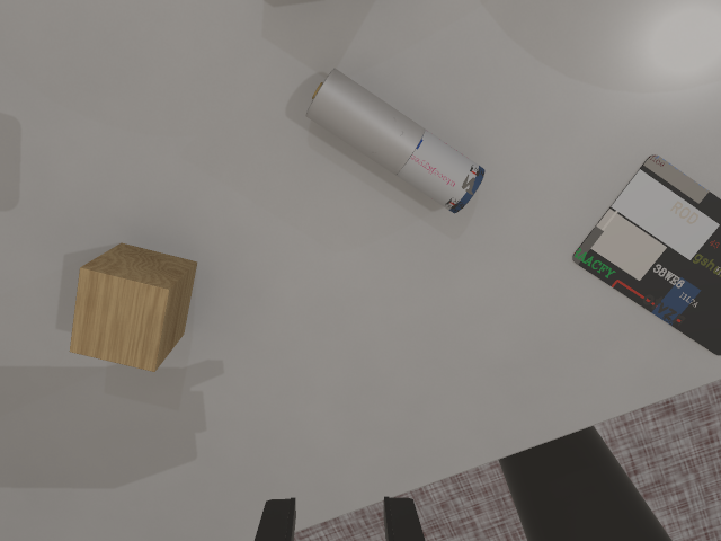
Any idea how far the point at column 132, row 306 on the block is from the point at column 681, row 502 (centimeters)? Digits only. 119
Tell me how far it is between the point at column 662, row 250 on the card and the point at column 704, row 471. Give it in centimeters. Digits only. 103.9
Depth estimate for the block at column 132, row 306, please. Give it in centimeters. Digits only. 21.5
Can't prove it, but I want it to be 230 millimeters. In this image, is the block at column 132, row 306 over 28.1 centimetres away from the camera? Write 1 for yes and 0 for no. 0
